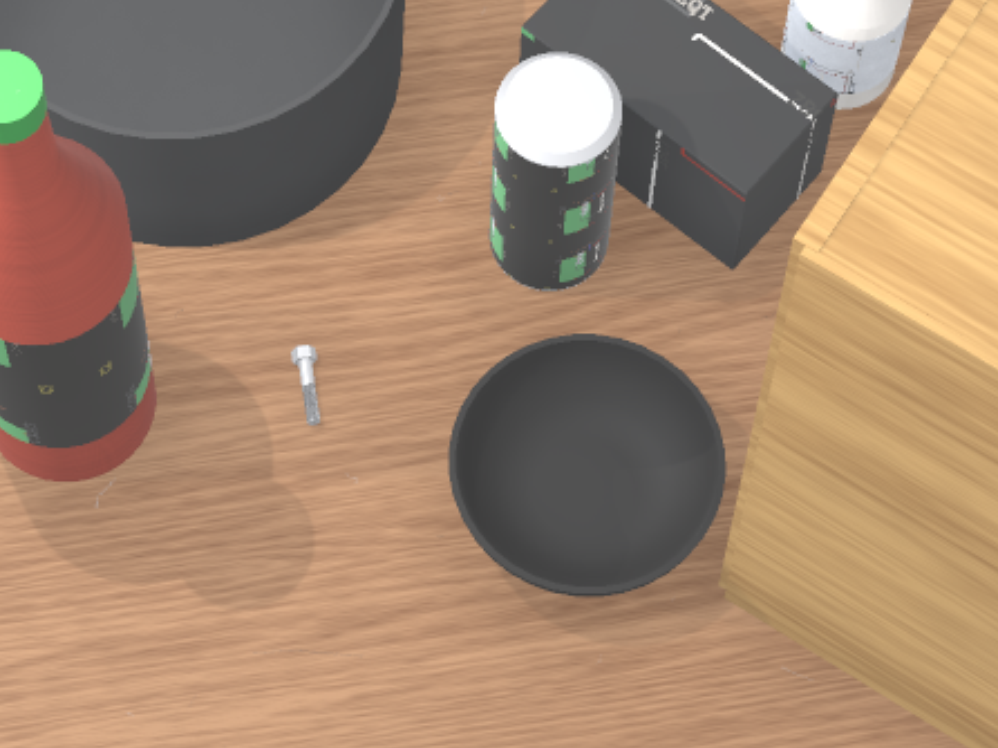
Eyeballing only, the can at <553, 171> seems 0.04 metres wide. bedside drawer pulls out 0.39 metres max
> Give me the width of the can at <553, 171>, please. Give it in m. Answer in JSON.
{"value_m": 0.05}
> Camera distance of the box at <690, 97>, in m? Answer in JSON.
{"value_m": 1.6}
